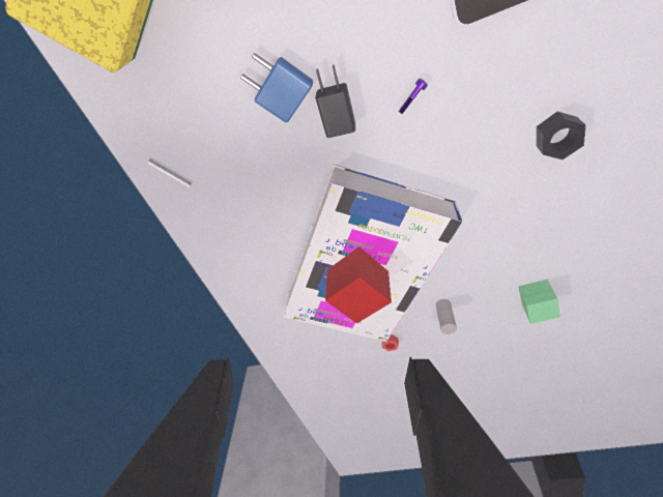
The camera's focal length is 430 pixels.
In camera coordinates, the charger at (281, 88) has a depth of 33.1 cm.
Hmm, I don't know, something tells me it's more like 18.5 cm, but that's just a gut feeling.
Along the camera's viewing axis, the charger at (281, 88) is 33.1 cm out.
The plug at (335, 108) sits 33.4 cm from the camera.
